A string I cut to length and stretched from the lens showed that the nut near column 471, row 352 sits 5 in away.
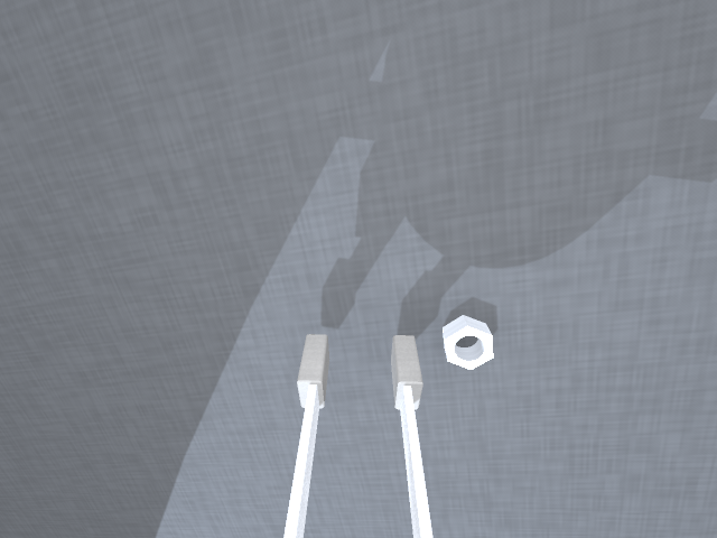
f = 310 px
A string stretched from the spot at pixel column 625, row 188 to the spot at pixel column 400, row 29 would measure 4 in.
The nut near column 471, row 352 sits 5 in from the camera.
